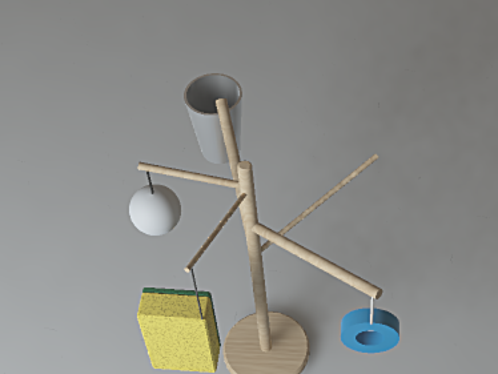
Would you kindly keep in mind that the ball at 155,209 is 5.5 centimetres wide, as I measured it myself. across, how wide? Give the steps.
Actual size ≈ 5.5 cm (from the question)
Answer: 5.5 cm
